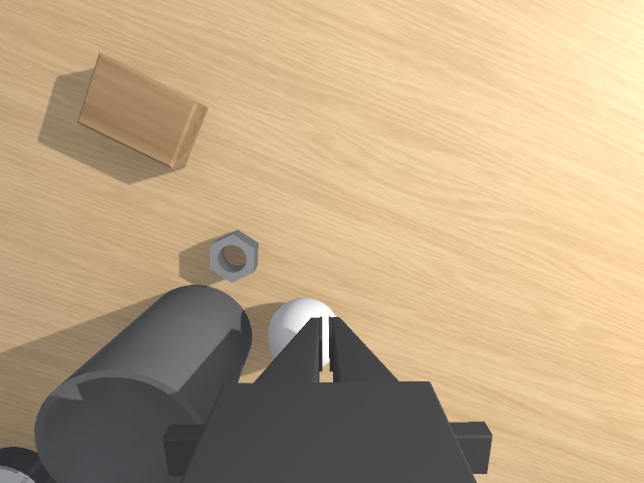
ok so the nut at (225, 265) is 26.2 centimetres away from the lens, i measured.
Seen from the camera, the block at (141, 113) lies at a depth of 22 centimetres.
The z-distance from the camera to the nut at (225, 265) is 26.2 centimetres.
